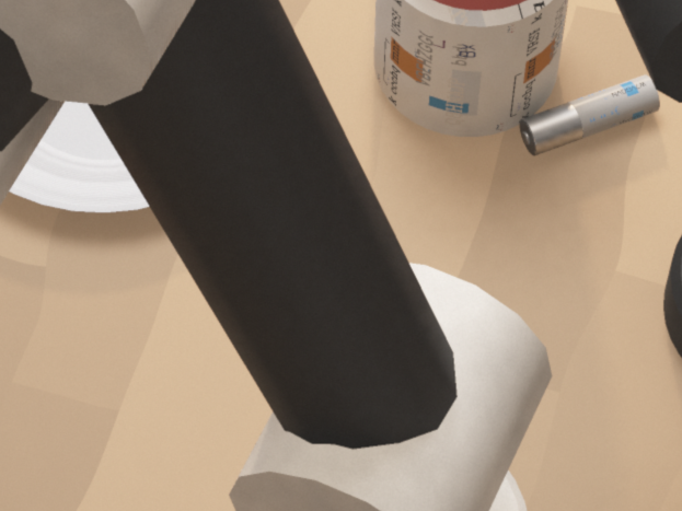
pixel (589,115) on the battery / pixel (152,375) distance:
23.8cm
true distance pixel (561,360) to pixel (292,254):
31.8cm
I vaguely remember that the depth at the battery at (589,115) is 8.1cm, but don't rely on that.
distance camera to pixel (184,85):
77.2cm
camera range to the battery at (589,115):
117.5cm
